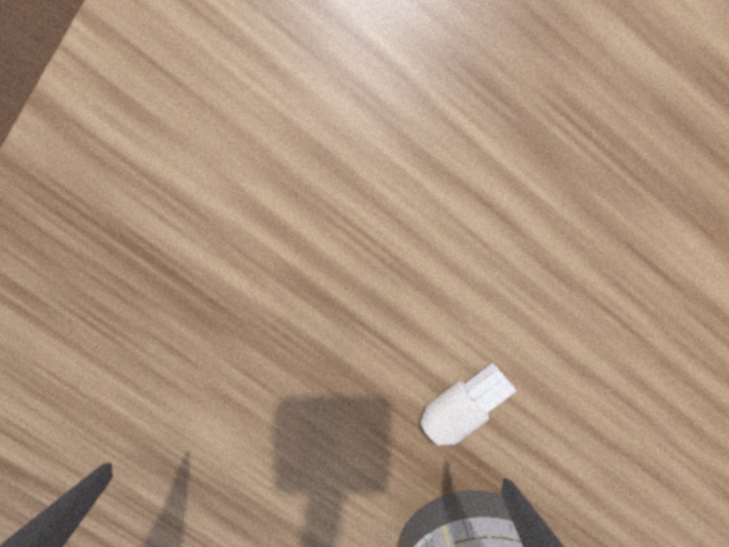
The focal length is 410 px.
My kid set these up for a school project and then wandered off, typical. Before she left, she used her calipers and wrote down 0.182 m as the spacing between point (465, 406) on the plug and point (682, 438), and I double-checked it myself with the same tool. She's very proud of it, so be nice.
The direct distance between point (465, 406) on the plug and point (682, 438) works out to 0.182 m.
